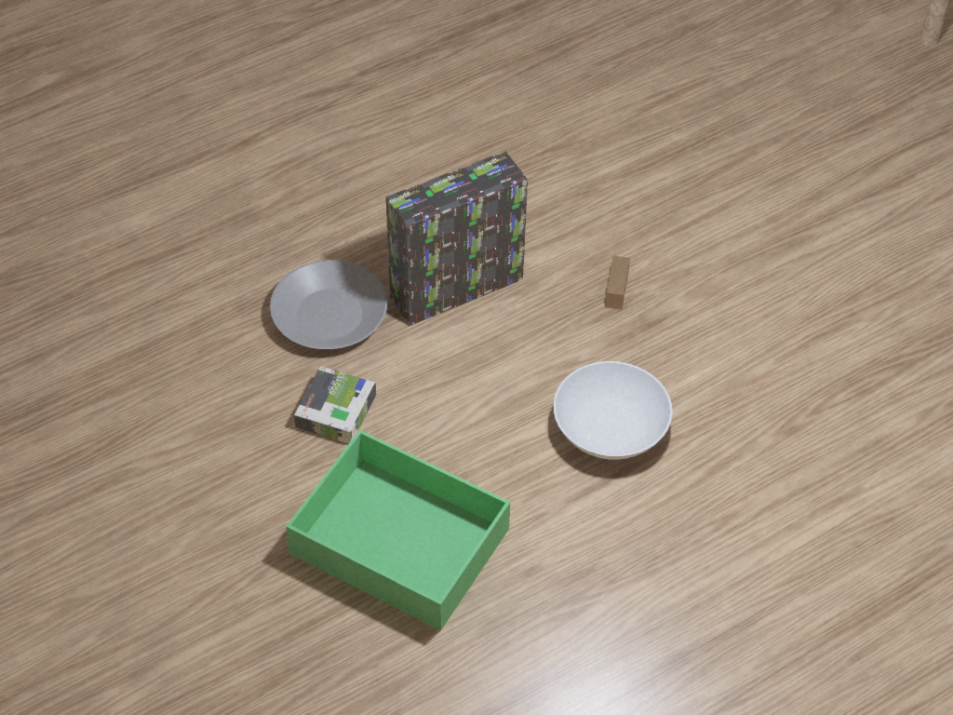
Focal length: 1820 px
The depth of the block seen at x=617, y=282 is 8 feet.
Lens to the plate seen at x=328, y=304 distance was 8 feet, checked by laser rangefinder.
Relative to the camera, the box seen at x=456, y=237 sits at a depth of 8 feet.
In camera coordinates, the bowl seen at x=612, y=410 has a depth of 8 feet.
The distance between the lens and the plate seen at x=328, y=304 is 8 feet.
